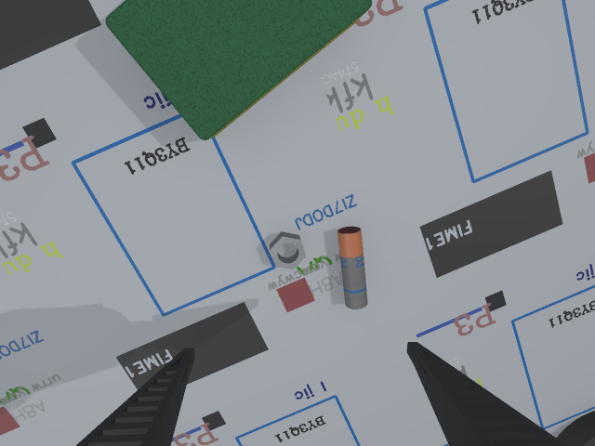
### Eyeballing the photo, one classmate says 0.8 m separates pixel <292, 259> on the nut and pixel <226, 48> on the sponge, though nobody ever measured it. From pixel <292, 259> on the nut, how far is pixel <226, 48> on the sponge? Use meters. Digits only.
0.121

